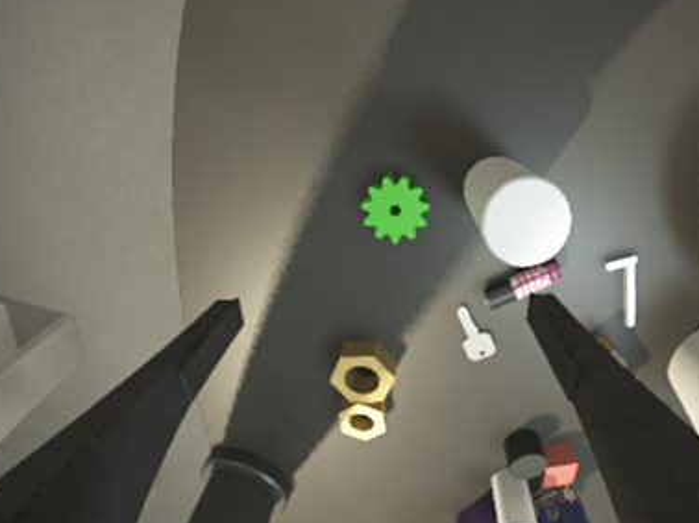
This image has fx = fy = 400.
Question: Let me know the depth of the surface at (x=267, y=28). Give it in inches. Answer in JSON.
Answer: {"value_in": 8.3}

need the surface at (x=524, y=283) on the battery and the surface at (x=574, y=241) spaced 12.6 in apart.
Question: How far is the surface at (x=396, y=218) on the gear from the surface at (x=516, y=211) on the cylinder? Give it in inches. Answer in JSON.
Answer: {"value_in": 3.3}

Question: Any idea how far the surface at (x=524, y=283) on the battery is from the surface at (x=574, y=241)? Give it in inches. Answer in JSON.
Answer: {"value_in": 1.7}

